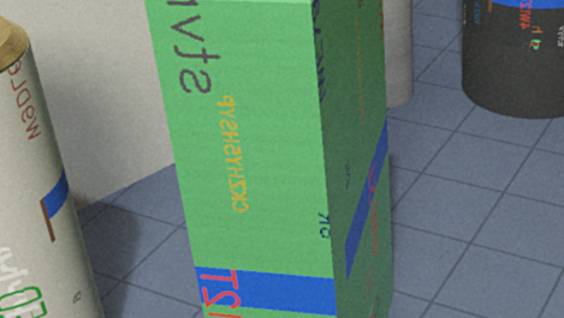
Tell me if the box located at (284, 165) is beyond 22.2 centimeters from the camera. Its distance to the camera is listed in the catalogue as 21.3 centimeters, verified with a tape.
No
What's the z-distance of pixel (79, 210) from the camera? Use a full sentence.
The camera is separated from pixel (79, 210) by 39.3 centimeters.
